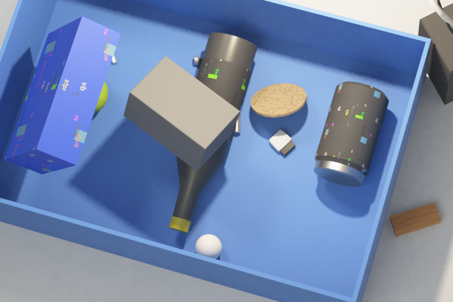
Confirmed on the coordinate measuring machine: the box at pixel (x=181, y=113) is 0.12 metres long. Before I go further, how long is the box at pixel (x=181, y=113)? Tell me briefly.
Along its longest axis, the box at pixel (x=181, y=113) measures 0.12 metres.
